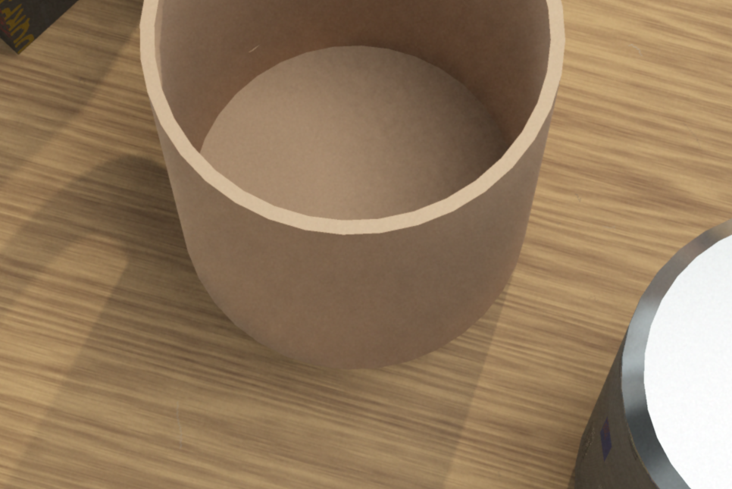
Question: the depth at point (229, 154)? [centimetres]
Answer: 55.6 cm

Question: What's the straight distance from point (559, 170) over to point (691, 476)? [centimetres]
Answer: 15.1 cm

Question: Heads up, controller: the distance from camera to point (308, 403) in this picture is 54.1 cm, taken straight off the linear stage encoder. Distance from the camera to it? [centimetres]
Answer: 54.1 cm

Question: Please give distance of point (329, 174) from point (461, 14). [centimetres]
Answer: 5.8 cm

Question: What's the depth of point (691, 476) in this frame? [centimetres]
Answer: 42.4 cm

